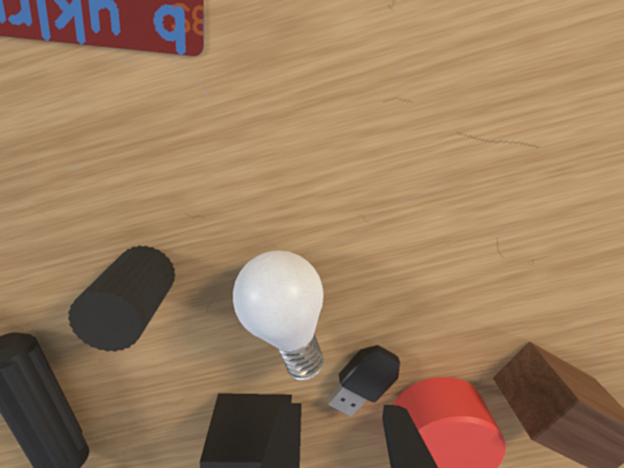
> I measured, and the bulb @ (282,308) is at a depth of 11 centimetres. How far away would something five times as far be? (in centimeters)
55 centimetres
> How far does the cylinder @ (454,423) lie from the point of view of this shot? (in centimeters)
13.7 centimetres
